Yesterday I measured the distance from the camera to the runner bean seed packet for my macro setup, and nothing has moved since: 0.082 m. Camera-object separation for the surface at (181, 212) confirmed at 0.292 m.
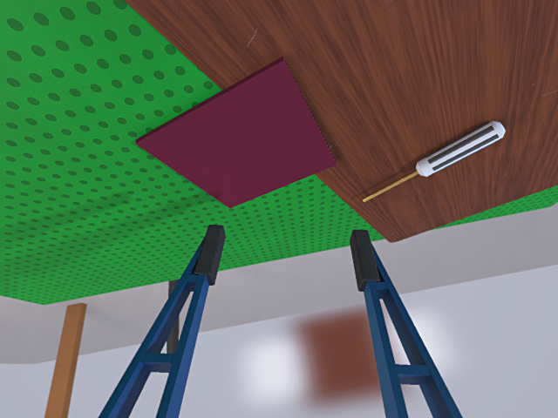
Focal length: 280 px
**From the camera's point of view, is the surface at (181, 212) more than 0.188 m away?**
yep

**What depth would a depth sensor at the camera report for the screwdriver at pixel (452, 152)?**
Depth: 0.253 m.

